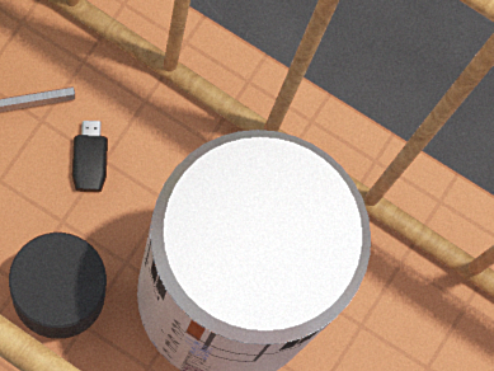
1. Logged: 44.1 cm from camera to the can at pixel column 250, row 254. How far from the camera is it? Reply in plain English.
The depth is 44.1 cm.
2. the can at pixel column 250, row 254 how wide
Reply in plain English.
7.2 cm
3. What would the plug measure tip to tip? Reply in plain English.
3.1 cm.
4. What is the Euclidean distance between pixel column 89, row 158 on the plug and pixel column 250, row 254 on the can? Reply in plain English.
13.3 cm
